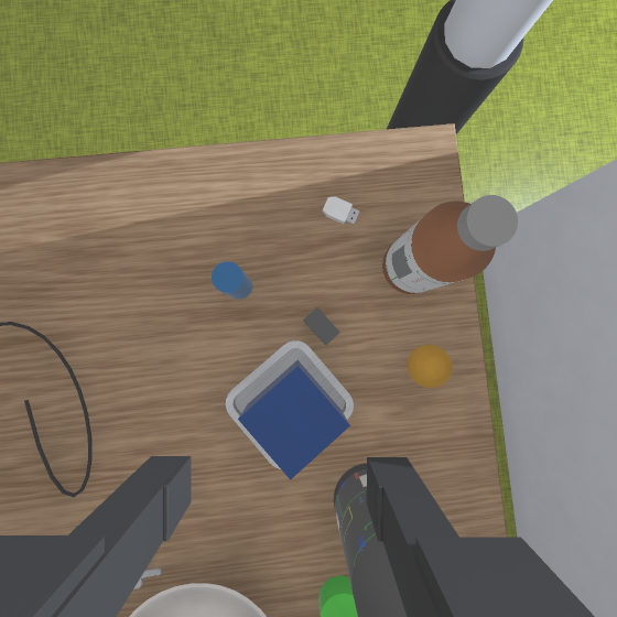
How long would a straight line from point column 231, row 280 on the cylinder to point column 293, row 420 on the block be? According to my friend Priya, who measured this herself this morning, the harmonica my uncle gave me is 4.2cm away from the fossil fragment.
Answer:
12.1cm
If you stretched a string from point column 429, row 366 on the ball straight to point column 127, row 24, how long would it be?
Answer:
118.7cm
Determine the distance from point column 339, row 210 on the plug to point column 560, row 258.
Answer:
55.2cm
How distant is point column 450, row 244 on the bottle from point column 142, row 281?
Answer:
28cm
